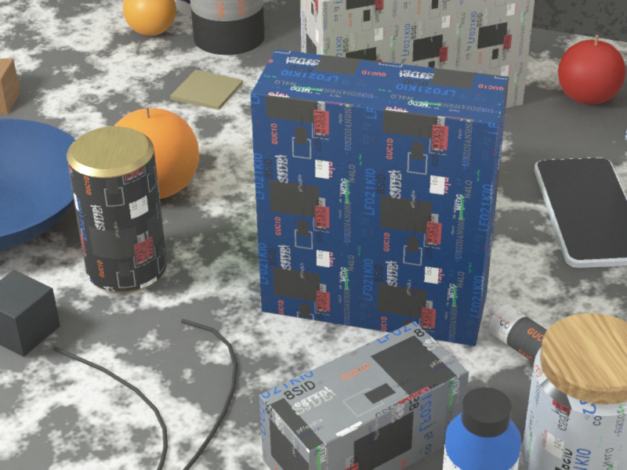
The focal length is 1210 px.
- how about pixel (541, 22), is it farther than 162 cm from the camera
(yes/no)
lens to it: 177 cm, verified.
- yes
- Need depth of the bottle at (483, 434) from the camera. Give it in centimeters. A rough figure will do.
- ~86 cm
